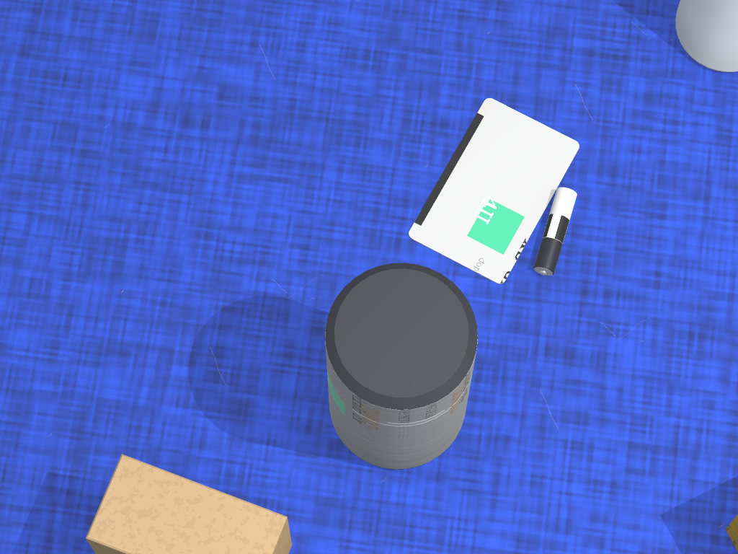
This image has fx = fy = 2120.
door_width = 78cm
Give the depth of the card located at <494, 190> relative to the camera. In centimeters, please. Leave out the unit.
106.3
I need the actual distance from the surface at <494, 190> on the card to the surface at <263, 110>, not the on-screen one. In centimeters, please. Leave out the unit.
12.4
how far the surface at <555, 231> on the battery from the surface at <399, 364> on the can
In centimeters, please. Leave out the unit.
16.9
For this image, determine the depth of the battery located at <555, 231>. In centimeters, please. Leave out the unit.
104.6
